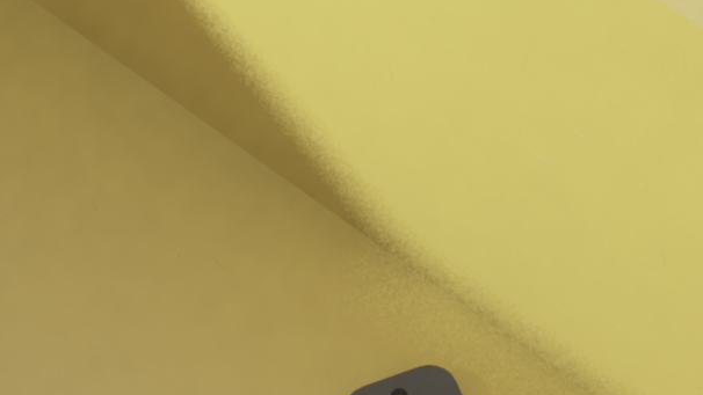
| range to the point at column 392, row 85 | 680 millimetres |
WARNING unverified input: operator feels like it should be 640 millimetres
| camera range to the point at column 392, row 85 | 680 millimetres |
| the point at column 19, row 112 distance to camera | 769 millimetres |
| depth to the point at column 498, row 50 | 635 millimetres |
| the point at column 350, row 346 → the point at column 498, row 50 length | 120 millimetres |
